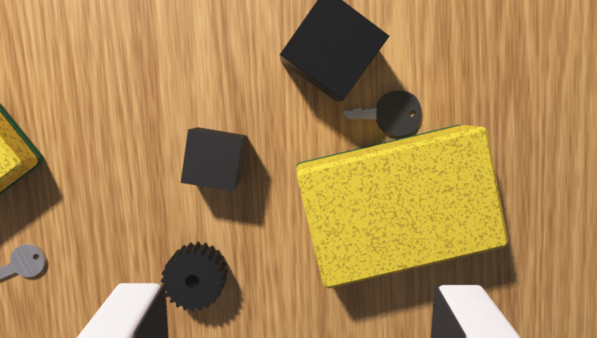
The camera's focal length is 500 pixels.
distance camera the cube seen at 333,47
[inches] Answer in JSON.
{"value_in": 9.8}
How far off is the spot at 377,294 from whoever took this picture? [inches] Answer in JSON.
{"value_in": 12.1}
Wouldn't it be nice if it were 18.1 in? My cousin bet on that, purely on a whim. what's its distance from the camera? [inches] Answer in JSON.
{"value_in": 12.1}
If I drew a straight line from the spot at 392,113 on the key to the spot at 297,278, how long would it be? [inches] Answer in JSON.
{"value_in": 4.5}
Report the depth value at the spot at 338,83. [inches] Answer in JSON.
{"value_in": 9.9}
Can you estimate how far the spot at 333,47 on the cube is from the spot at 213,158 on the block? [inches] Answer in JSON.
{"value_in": 3.4}
